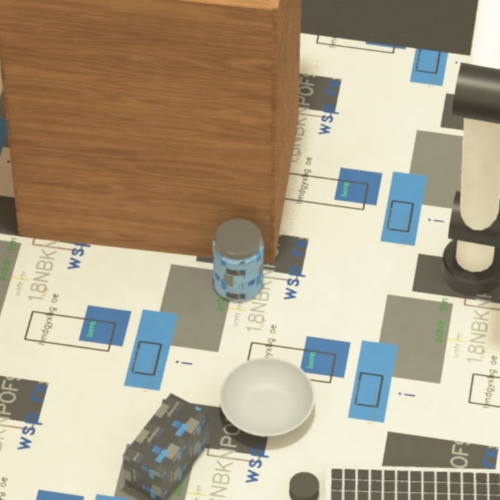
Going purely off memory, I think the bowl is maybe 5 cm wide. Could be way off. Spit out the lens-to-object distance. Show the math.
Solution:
True span: about 13.9 cm
Edge pixels: (219, 396), (314, 396)
Span in pixels = 314 - 219 = 95 px
Focal length: about 2610 px
Distance from the camera = focal length * true span / span in pixels = 2610 * 13.9 / 95 = 381.9 cm
